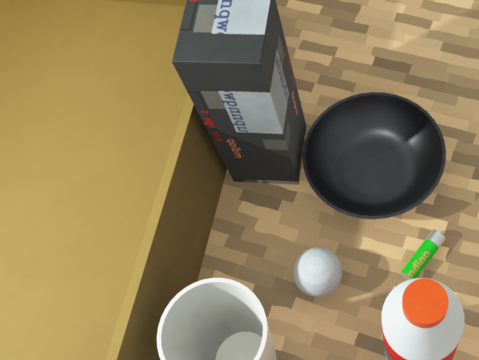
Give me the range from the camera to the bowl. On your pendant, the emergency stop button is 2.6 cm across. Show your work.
Physical size ≈ 13.1 cm
Opposite edges: (303, 152), (445, 159)
Apparent size = √((445 − 303)² + (159 − 152)²) = 142 px
Focal length ≈ 660 px
Depth = focal length × physical size ÷ apparent size = 660 × 13.1 ÷ 142 = 60.9 cm
